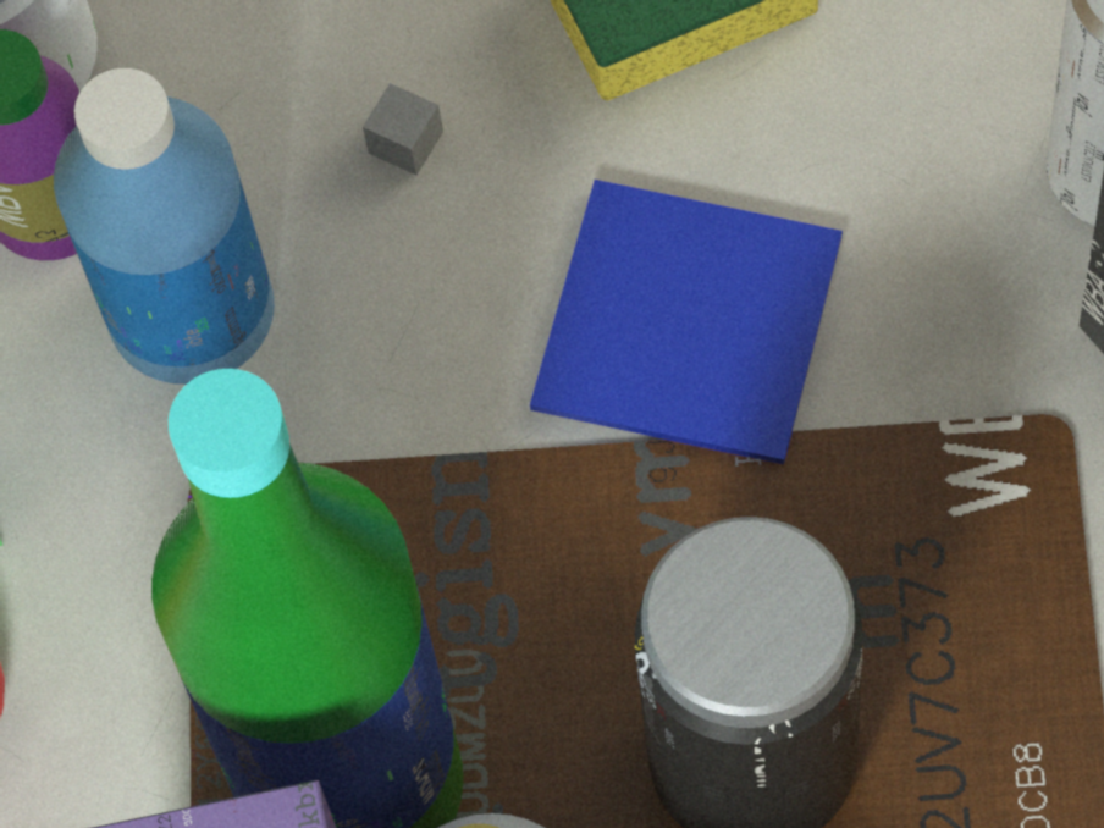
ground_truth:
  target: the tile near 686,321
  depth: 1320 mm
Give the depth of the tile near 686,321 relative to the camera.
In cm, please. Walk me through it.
Distance from the camera = 132.0 cm (your figure)
No estimate is needed, so the answer is 132.0 cm.
